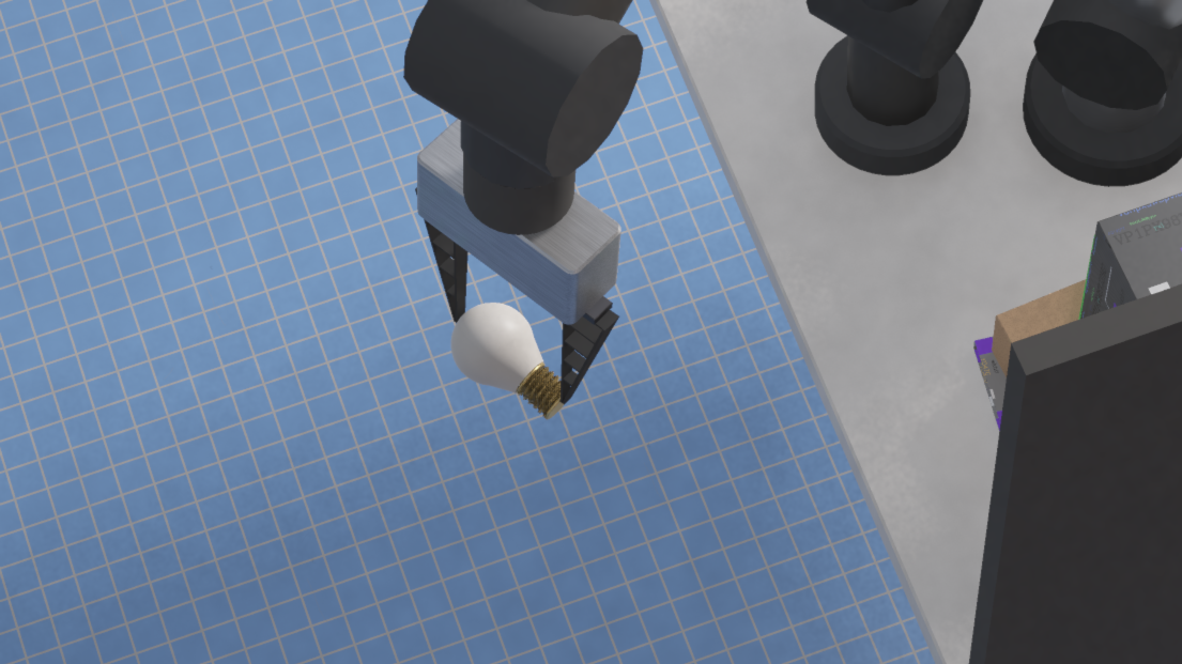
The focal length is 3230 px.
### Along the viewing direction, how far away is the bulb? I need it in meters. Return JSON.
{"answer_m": 1.98}

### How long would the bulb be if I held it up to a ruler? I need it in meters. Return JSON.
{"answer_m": 0.07}

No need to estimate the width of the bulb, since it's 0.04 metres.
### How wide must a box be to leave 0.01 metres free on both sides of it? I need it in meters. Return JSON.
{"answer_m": 0.06}

